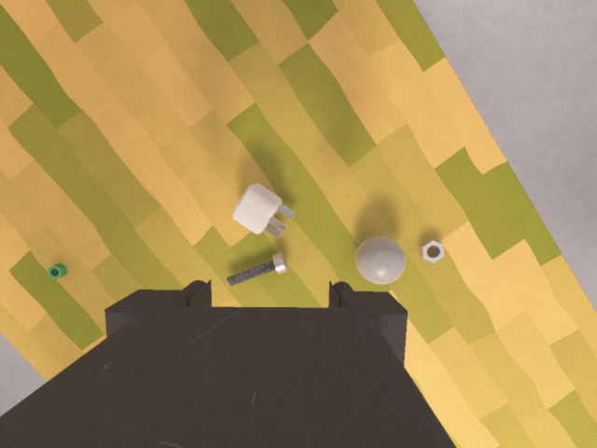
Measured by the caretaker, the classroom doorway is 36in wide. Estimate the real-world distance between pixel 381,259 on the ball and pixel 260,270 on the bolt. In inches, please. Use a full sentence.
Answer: The vector from pixel 381,259 on the ball to pixel 260,270 on the bolt has a length of 4.3in.
